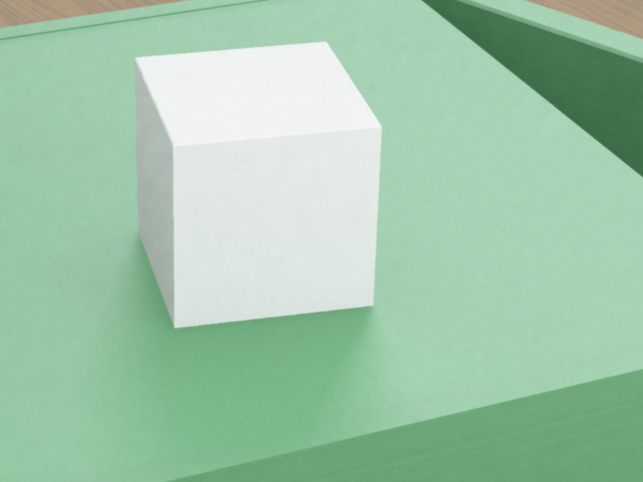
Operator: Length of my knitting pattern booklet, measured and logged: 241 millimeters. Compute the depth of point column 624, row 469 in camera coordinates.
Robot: It's about 460 millimeters away.
